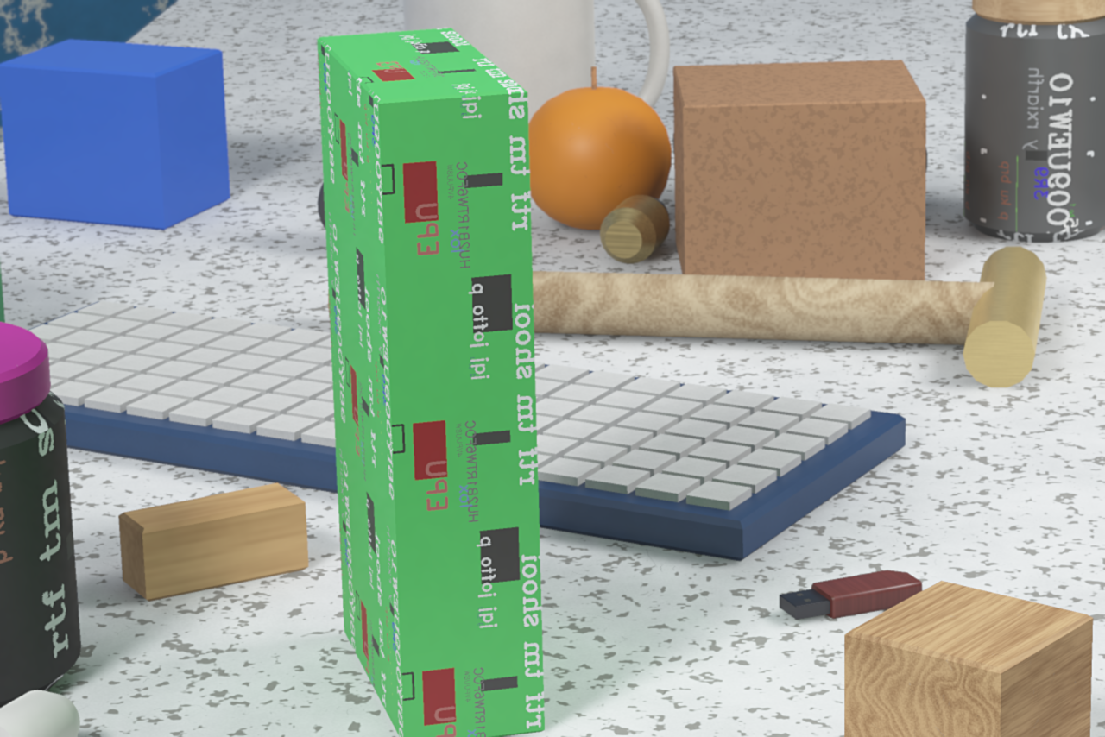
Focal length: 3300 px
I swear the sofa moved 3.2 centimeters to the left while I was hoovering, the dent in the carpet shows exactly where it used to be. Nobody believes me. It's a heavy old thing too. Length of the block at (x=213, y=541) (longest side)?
6 centimeters
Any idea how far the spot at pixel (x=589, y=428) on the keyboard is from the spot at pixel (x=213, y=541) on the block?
16.1 centimeters
